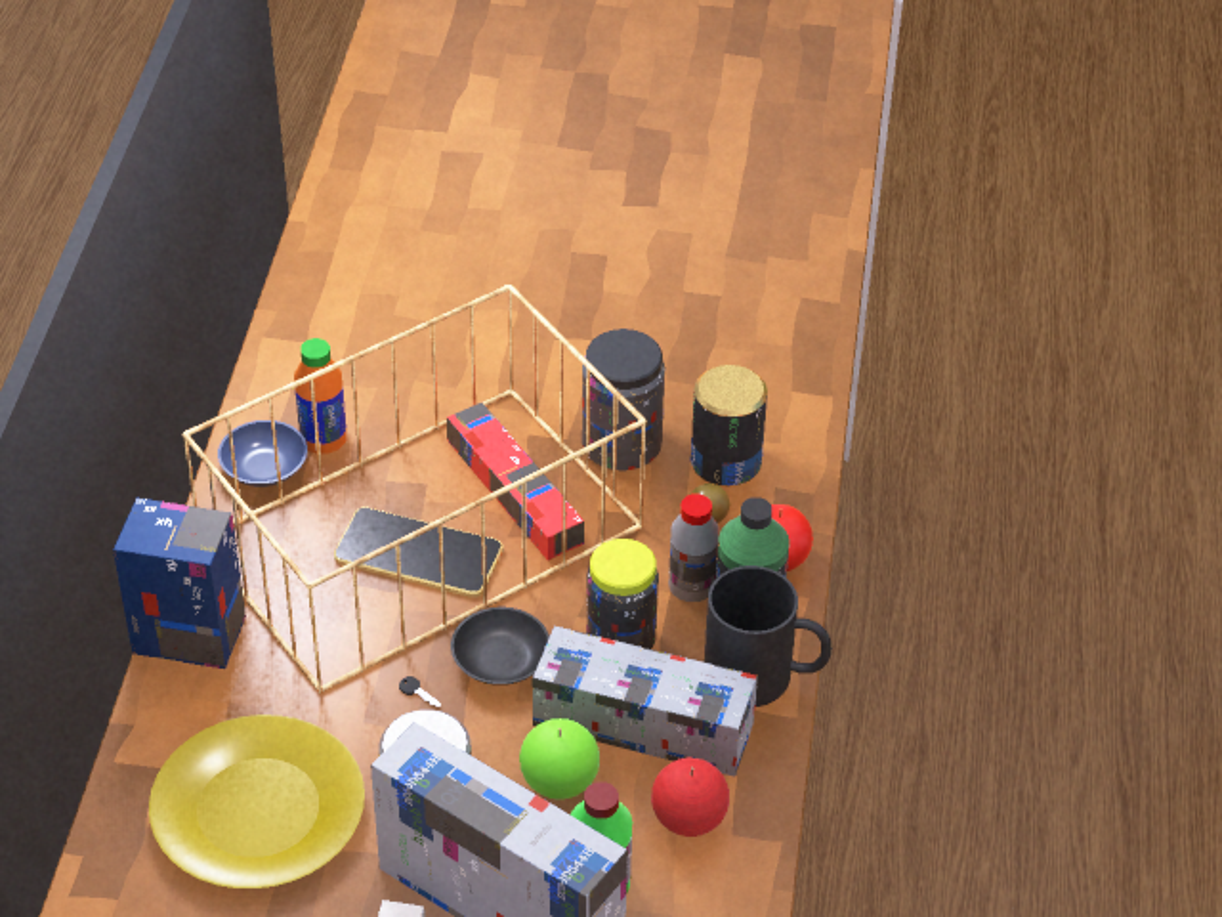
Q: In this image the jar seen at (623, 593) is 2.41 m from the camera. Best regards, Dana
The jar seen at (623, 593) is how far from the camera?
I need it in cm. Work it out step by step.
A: Distance from the camera: about 241.0 cm (given)
No estimate is needed, so the answer is 241.0 cm.
